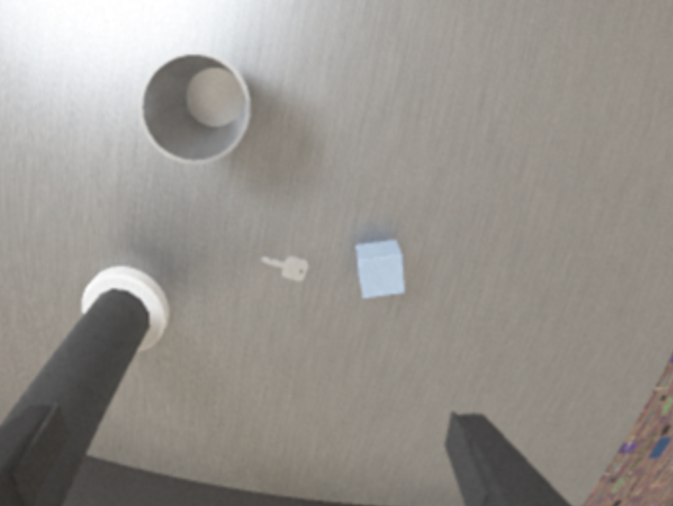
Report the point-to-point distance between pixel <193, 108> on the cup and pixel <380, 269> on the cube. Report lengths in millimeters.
217

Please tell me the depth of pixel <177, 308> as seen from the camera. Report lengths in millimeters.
497

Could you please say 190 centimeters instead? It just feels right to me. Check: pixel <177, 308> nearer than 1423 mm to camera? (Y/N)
Y

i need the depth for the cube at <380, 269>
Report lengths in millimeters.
449

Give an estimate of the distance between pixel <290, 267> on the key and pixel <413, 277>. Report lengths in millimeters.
119

